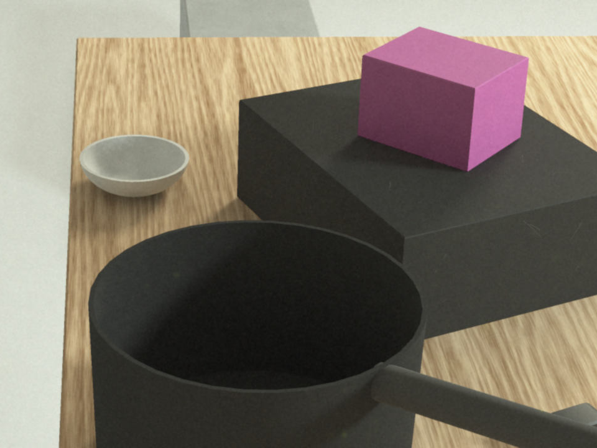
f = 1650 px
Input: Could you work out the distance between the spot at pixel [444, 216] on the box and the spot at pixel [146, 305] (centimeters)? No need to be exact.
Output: ~22 cm
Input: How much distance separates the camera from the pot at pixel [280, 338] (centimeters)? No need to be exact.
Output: ~110 cm
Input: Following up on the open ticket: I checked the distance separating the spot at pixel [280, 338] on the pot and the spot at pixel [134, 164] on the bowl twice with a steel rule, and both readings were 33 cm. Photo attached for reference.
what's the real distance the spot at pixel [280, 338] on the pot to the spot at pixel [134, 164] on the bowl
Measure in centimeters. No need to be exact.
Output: 33 cm
